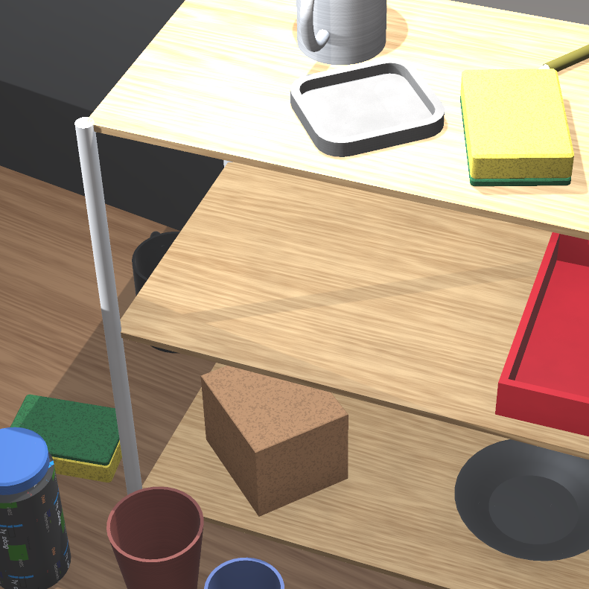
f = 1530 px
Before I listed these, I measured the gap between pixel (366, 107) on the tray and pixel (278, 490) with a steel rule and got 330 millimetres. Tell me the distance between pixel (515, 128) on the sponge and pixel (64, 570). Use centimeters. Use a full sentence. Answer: From pixel (515, 128) on the sponge to pixel (64, 570) it is 46.6cm.
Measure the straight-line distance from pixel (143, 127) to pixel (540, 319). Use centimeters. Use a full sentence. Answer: A straight line from pixel (143, 127) to pixel (540, 319) would be 30.3cm long.
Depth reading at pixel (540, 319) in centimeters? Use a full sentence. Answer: Relative to the camera, pixel (540, 319) sits at a depth of 102.8cm.
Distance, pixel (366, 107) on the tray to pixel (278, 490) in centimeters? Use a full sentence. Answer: Taking depth into account, pixel (366, 107) on the tray and pixel (278, 490) are 33cm apart.
